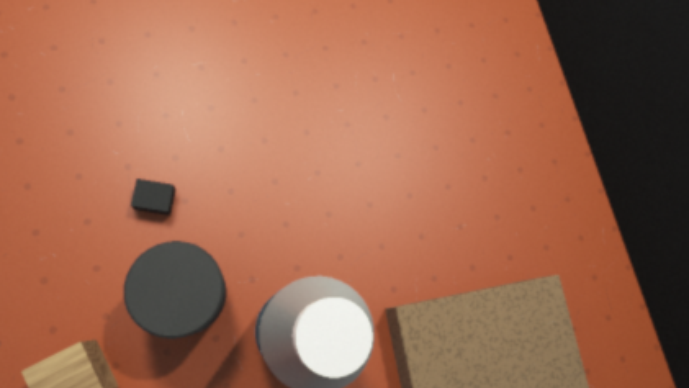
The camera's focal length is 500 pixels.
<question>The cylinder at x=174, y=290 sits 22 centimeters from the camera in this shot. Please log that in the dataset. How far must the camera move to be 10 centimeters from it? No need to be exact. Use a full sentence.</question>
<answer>That comes to 12 centimeters.</answer>
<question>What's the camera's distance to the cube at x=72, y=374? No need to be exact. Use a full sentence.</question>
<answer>The depth at the cube at x=72, y=374 is 22 centimeters.</answer>
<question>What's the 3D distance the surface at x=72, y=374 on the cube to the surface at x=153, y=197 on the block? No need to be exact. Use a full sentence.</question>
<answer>The segment joining the surface at x=72, y=374 on the cube and the surface at x=153, y=197 on the block has a length of 9 centimeters.</answer>
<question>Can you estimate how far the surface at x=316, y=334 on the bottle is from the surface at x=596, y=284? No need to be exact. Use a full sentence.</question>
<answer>The 3D distance between the surface at x=316, y=334 on the bottle and the surface at x=596, y=284 comes to 23 centimeters.</answer>
